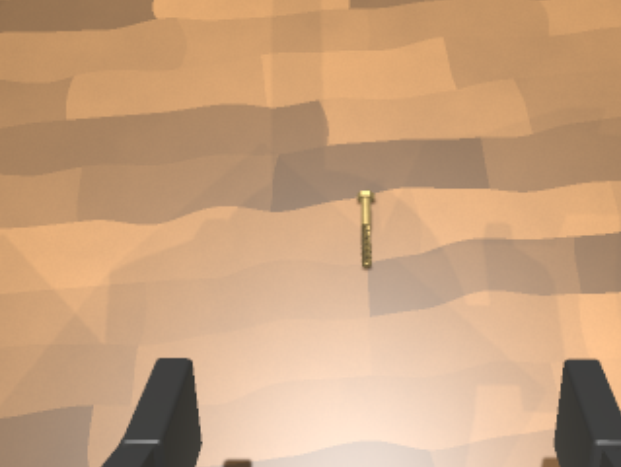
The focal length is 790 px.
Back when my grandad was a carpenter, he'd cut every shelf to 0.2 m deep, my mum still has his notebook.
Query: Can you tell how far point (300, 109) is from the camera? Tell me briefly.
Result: In camera coordinates, point (300, 109) has a depth of 0.259 m.
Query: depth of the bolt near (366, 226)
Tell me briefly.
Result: Along the camera's viewing axis, the bolt near (366, 226) is 0.234 m out.
